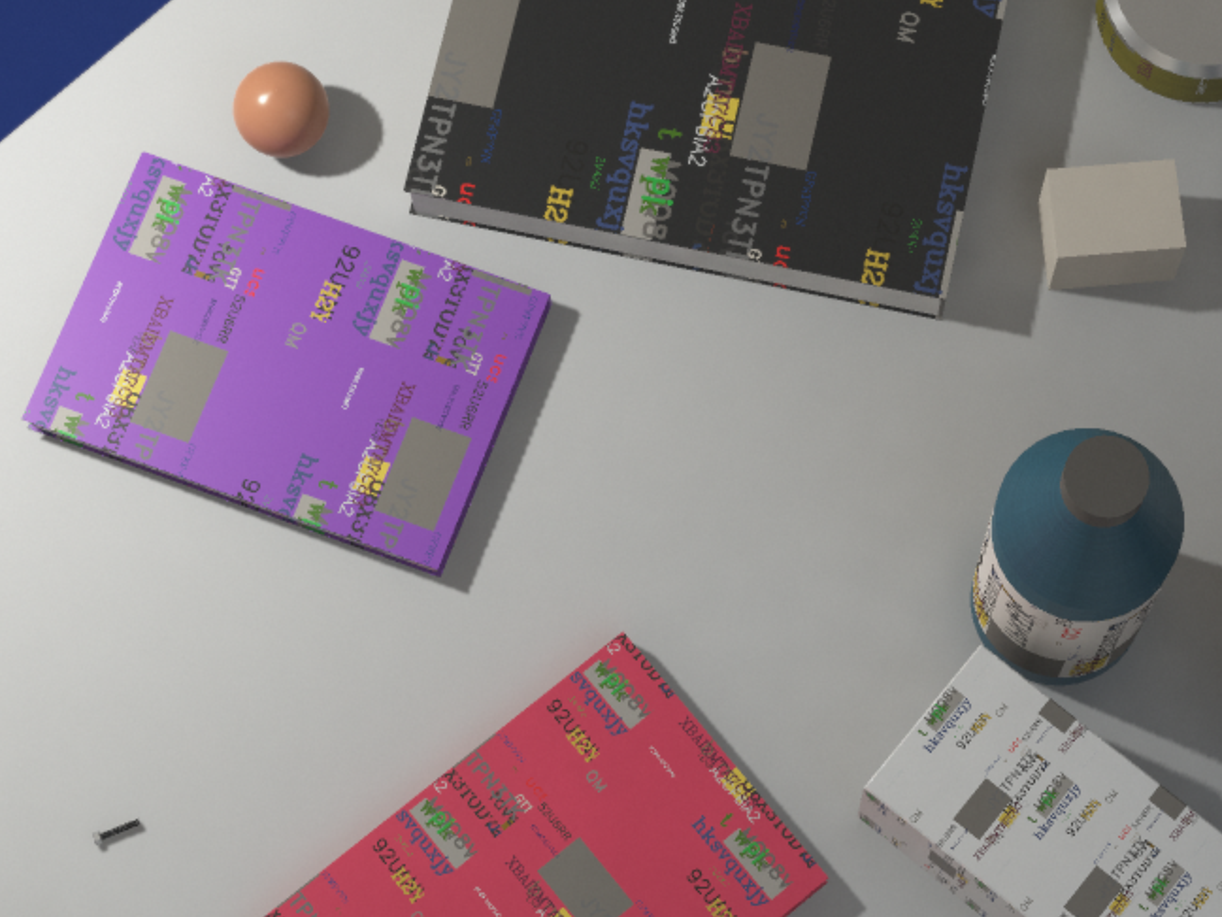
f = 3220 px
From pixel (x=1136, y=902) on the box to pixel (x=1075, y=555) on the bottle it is 143 millimetres.
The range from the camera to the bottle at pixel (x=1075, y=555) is 1152 millimetres.
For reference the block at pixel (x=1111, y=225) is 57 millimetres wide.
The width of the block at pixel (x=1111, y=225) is 57 millimetres.
